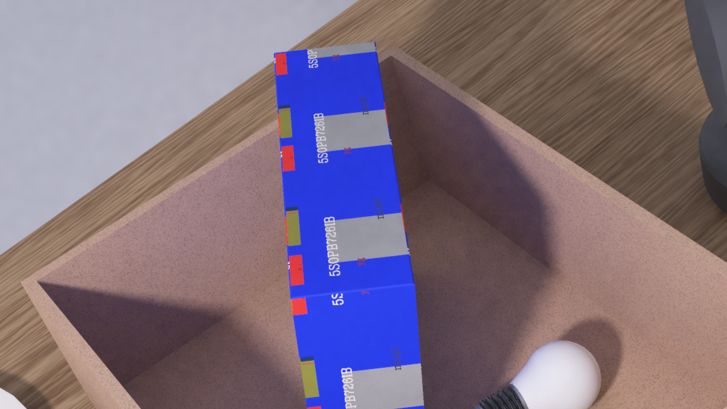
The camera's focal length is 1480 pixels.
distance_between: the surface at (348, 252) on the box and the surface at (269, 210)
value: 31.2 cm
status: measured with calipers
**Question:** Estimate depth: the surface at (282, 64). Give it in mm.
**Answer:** 1046

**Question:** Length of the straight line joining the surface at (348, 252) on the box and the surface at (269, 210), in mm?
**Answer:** 312

